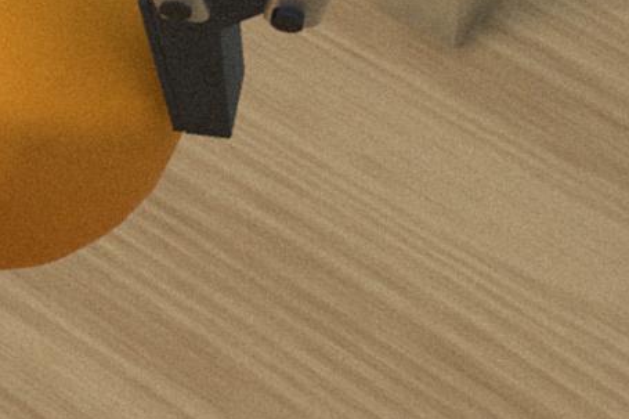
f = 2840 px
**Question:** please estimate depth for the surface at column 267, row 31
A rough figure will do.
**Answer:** 177 centimeters

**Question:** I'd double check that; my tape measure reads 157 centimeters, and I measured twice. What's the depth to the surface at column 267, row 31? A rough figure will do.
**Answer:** 157 centimeters

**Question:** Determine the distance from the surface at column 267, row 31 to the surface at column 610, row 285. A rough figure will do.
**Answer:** 25 centimeters

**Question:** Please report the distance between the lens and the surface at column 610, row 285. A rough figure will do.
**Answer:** 147 centimeters

